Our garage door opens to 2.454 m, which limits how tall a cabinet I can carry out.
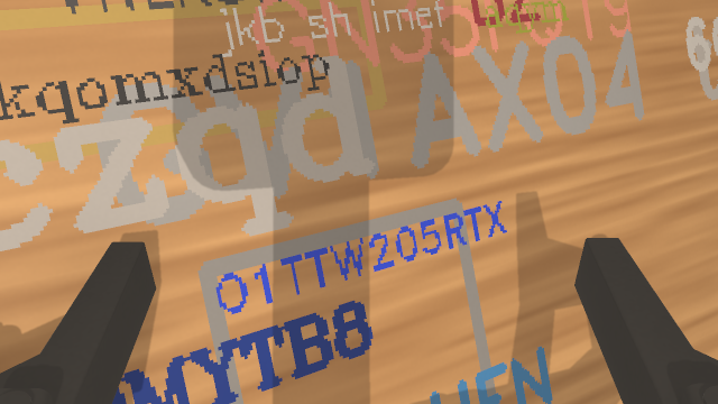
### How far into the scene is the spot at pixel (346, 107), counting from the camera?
around 0.128 m

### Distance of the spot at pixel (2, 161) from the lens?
around 0.099 m

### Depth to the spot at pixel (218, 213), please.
around 0.115 m

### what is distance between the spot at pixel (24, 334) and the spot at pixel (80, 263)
around 0.014 m

